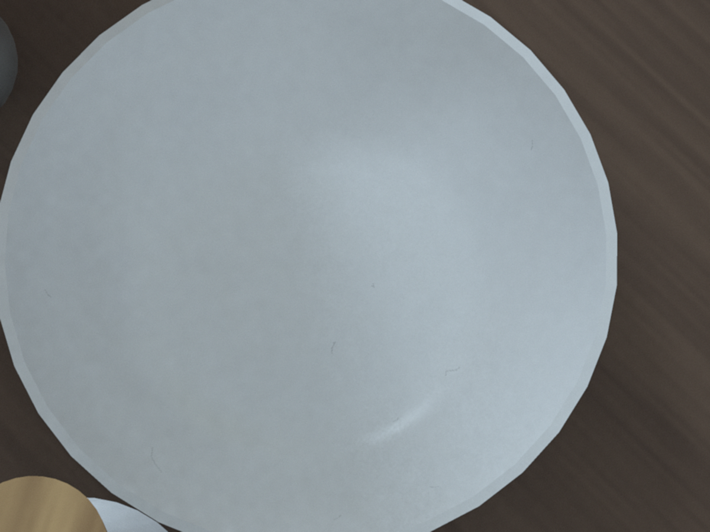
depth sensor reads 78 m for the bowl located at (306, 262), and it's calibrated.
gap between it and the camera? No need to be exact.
78 m can't be right. It looks like about 78cm.
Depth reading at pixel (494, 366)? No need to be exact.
Somewhere near 77cm.
